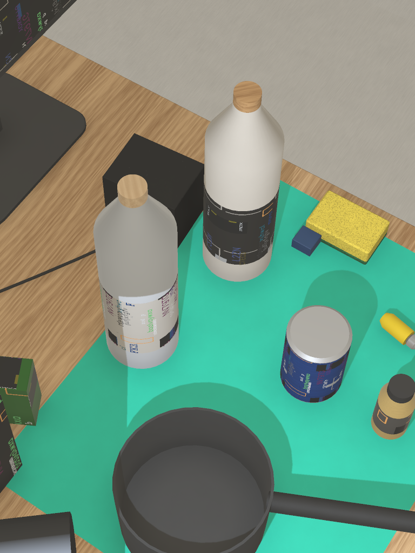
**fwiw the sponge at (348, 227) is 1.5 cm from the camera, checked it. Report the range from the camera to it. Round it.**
About 1.5 metres, going by the photo. Is 1.5 cm a typo?

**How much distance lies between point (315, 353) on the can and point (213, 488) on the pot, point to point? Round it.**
I'd say 0.2 metres.

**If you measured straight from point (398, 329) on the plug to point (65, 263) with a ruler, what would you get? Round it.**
0.4 metres or so.

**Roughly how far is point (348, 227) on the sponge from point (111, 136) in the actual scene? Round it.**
Roughly 0.3 metres in a straight line.

